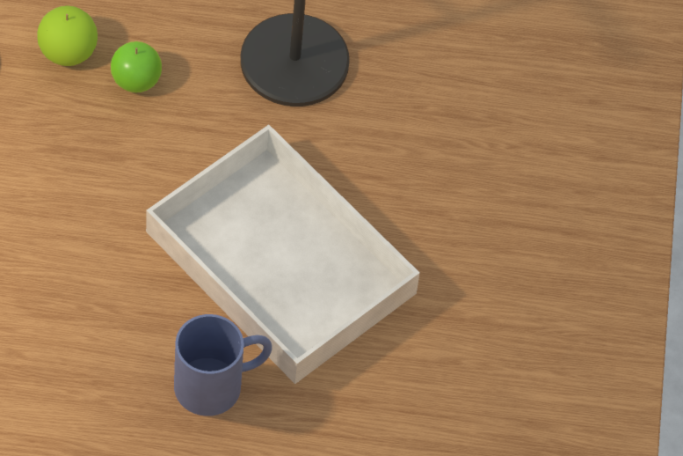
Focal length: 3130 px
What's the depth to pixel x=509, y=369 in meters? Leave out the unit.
3.59
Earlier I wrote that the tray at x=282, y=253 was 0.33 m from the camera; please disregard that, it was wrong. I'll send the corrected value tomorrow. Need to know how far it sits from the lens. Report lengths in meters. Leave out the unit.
3.65
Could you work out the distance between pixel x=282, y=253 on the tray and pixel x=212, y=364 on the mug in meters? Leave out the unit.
0.17
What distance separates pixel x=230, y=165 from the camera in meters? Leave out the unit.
3.68
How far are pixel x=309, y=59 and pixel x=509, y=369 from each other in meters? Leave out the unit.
0.47
